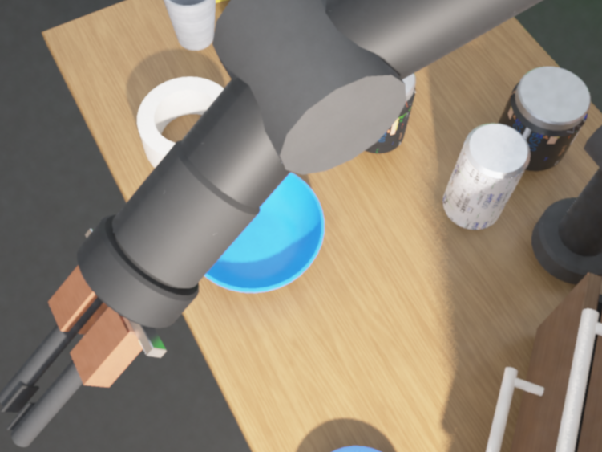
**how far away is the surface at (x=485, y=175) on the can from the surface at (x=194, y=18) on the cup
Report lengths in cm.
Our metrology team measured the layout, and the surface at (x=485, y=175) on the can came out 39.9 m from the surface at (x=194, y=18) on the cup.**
I think there's been a mix-up: it looks like 39.9 centimetres, not 39.9 m.

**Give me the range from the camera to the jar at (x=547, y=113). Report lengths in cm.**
about 79.2 centimetres

